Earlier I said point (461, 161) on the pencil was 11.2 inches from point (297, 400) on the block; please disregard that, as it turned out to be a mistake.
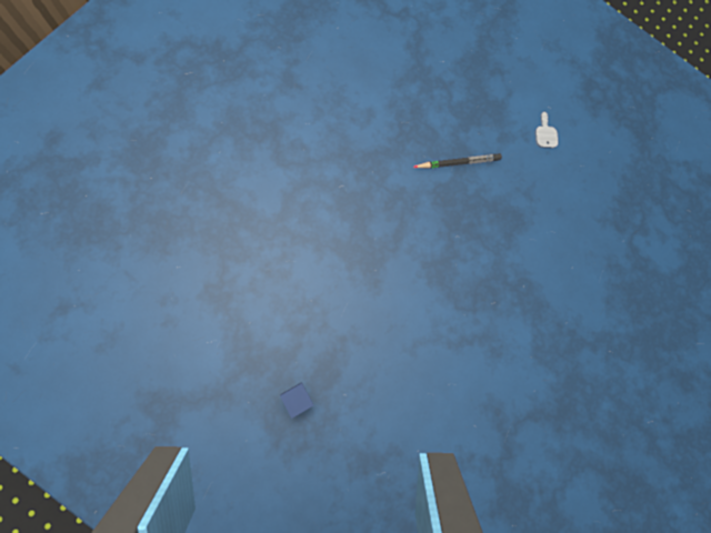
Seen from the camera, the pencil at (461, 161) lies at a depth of 20.1 inches.
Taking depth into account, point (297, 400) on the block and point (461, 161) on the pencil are 12.5 inches apart.
